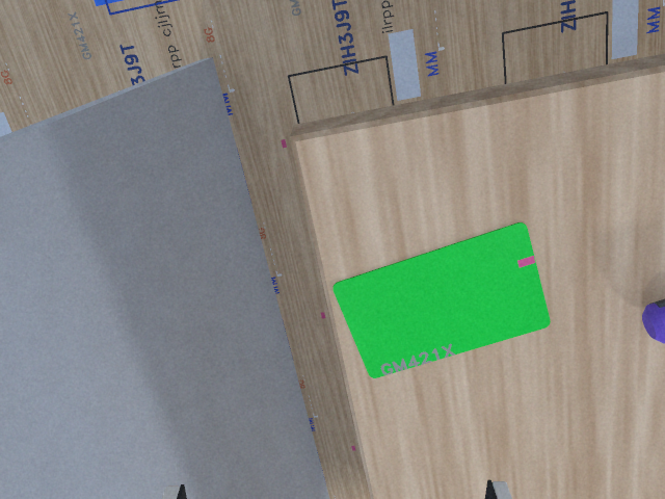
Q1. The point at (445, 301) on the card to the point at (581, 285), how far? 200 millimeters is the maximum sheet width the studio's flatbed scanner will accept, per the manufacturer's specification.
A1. Measured point to point, the point at (445, 301) on the card and the point at (581, 285) are 59 millimeters apart.

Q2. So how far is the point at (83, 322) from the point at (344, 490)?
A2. Measured in 3D, the distance from the point at (83, 322) to the point at (344, 490) is 944 millimeters.

